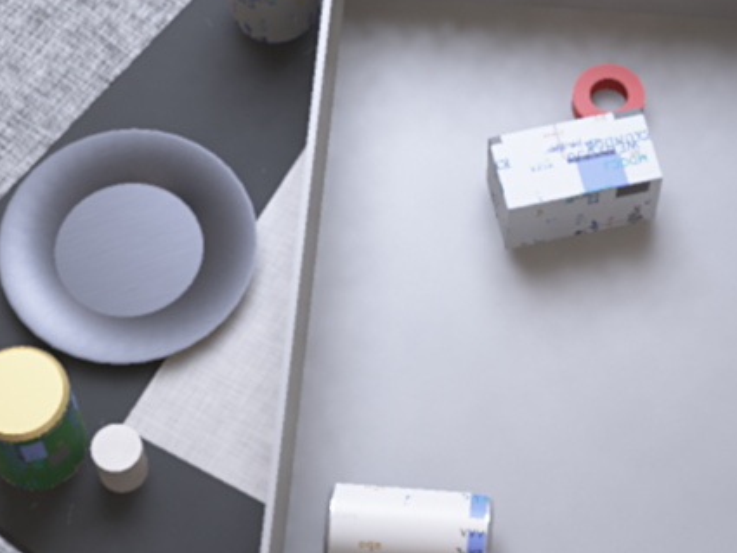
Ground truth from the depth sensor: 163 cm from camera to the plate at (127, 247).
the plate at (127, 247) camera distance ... 163 cm
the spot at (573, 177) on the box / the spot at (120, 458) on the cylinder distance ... 36 cm
